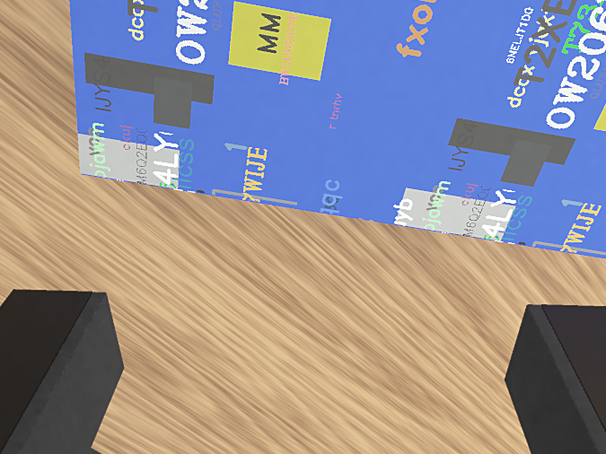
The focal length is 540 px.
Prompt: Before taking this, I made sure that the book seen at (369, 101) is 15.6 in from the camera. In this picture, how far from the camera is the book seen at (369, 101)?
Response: The depth is 15.6 in.

